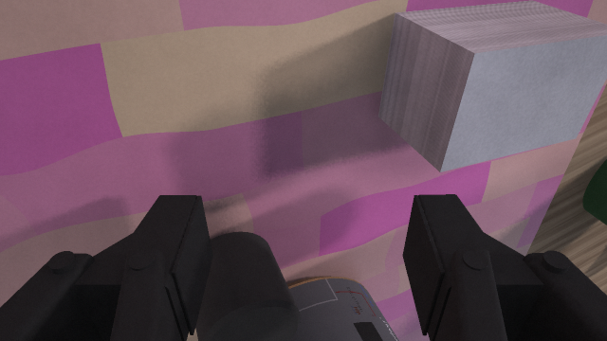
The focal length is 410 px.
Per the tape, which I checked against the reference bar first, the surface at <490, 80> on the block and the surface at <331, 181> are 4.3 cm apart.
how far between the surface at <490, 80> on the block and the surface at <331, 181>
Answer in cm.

It comes to 4.3 cm.

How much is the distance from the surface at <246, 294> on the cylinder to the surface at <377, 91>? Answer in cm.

It comes to 5 cm.

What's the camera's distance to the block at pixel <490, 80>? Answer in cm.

It's 6.7 cm away.

